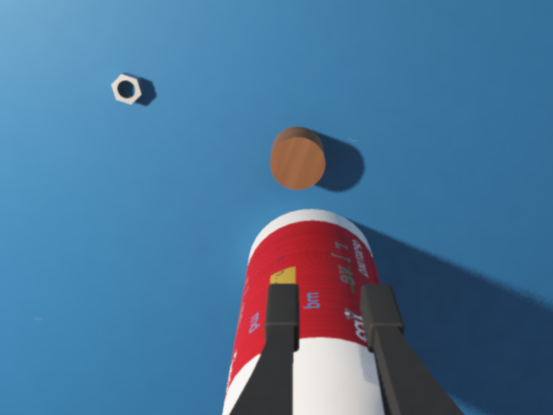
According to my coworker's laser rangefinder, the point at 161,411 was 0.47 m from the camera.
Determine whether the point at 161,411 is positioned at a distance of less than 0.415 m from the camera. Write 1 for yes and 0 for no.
0

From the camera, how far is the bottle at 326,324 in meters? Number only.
0.261

